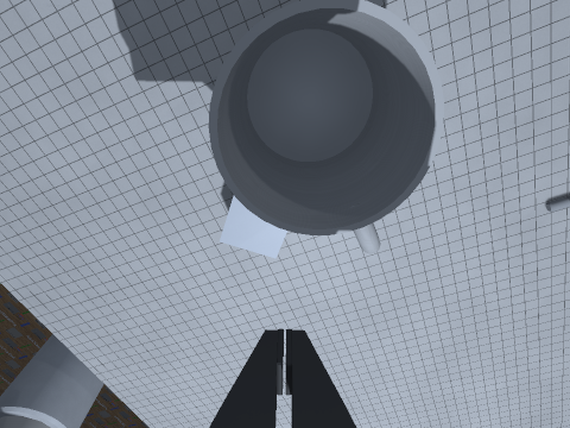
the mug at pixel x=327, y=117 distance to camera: 19.4 cm
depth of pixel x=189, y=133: 20.4 cm
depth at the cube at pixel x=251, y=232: 19.4 cm
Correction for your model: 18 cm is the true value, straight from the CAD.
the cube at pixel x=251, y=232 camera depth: 18 cm
